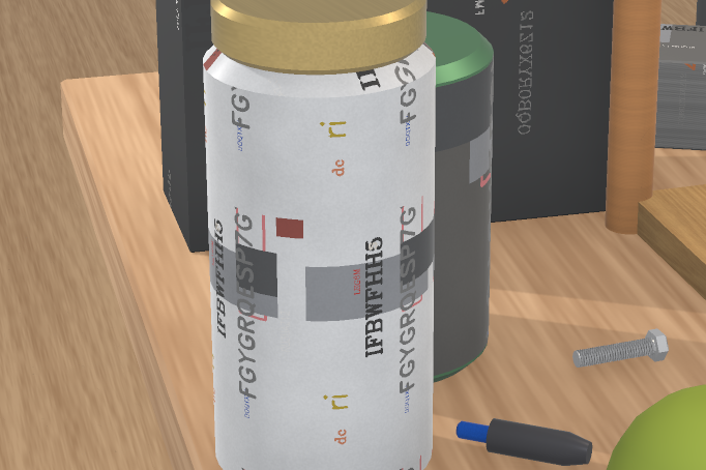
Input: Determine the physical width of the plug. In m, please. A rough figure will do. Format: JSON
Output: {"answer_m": 0.01}
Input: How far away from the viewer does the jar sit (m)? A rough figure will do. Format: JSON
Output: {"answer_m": 0.66}
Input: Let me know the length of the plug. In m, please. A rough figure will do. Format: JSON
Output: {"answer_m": 0.04}
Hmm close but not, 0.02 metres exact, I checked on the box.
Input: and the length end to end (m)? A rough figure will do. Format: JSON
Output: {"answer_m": 0.02}
